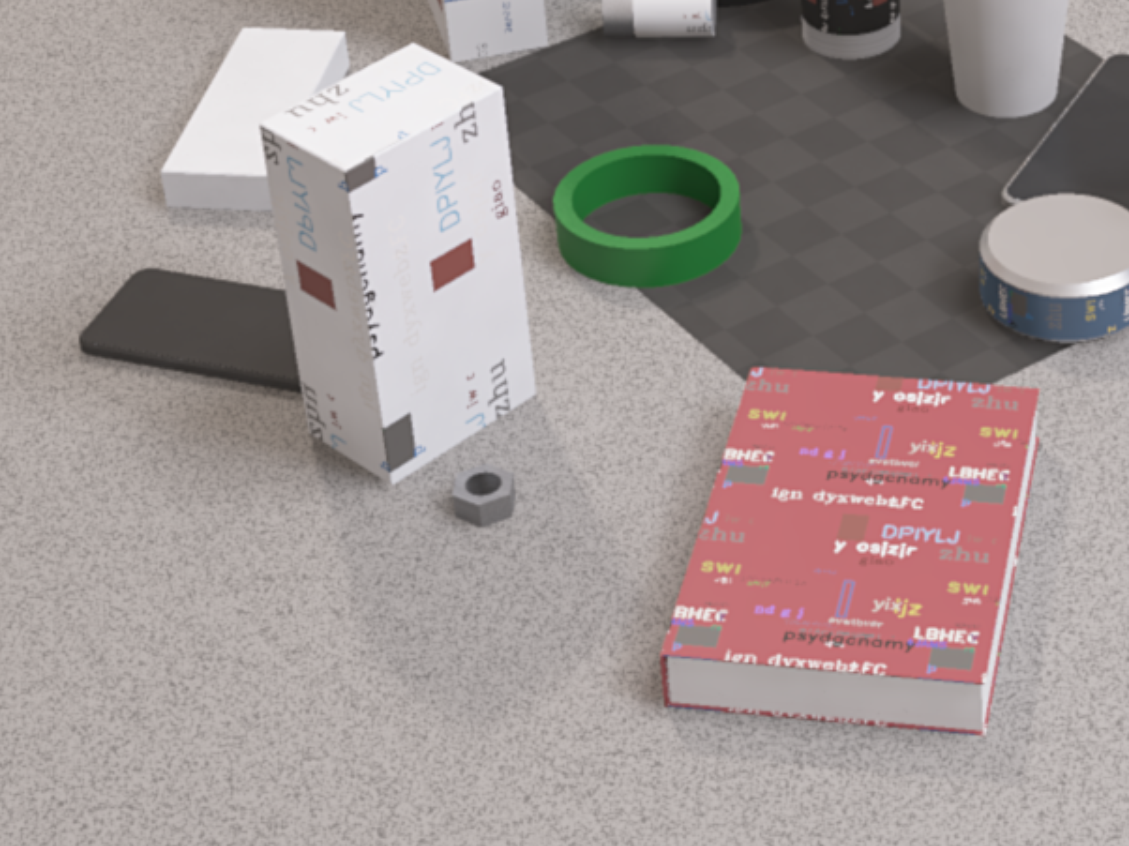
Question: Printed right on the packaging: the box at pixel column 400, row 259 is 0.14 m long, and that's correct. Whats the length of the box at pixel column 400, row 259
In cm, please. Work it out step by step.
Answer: Physical span = 14.0 cm (as stated)
No estimate is needed, so the answer is 14.0 cm.
